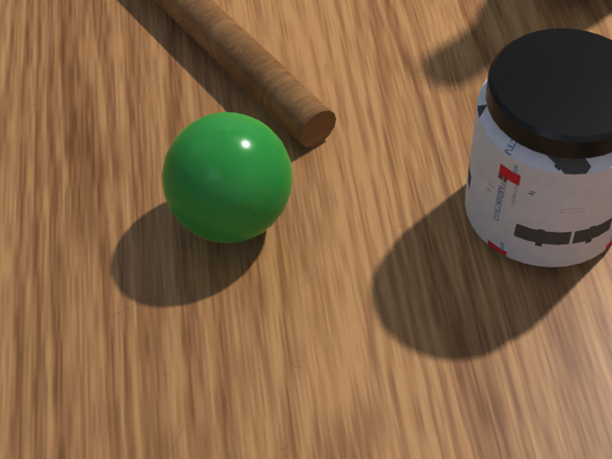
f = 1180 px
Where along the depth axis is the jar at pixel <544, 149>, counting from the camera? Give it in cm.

Around 54 centimetres.

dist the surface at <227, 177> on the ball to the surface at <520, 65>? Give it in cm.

Around 15 centimetres.

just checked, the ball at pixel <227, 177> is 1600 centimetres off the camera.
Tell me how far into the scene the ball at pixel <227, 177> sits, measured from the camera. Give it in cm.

Roughly 57.1 centimetres. The 1600 centimetres figure must have the wrong number or unit.

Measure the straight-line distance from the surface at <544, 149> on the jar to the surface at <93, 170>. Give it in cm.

Around 25.4 centimetres.

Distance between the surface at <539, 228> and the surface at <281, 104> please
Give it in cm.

Around 16.4 centimetres.

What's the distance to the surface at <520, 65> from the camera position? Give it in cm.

Around 56.1 centimetres.

